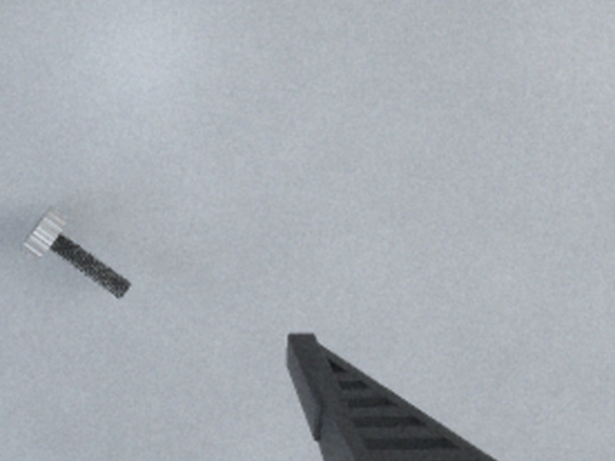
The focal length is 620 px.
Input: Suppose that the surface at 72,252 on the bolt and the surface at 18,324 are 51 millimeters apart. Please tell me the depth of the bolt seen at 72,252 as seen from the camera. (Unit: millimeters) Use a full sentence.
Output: The camera sees the bolt seen at 72,252 at a depth of 240mm.
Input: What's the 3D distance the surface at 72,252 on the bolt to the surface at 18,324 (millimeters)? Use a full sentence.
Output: The segment joining the surface at 72,252 on the bolt and the surface at 18,324 has a length of 51mm.
